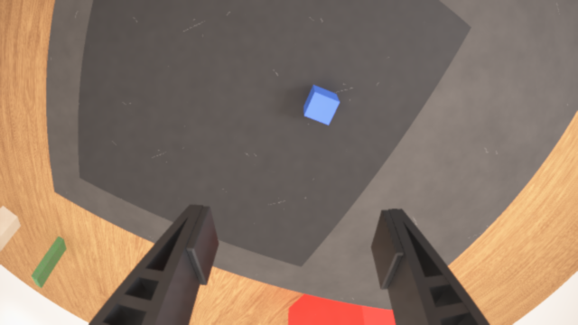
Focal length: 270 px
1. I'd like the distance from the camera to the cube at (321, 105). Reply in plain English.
10.3 inches or so.
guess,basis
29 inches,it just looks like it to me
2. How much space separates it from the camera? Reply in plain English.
Somewhere near 10.3 inches.
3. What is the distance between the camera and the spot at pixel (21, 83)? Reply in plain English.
37.4 inches or so.
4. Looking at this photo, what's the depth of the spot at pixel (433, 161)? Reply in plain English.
About 12.7 inches.
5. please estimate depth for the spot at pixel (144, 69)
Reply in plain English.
It's 10.6 inches away.
